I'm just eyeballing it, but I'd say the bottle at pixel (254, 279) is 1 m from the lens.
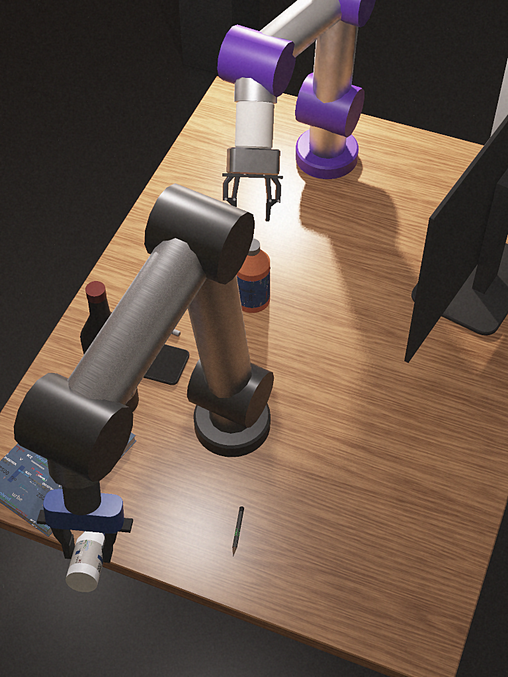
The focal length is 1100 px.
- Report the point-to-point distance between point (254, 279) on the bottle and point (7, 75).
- Roughly 2.2 m in a straight line.
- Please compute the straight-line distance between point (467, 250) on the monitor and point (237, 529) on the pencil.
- Around 0.6 m, point to point.
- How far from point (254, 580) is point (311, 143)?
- Estimated: 0.9 m.
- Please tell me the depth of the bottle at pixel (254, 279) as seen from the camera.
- Its depth is about 1.9 m.
